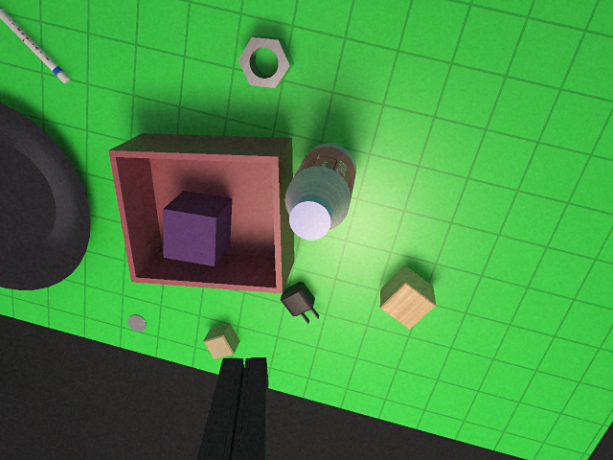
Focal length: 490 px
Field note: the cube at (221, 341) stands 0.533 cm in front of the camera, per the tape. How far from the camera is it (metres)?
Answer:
I think there's been a mix-up: it looks like 0.533 meters, not 0.533 cm.
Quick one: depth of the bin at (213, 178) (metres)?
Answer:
0.482 meters
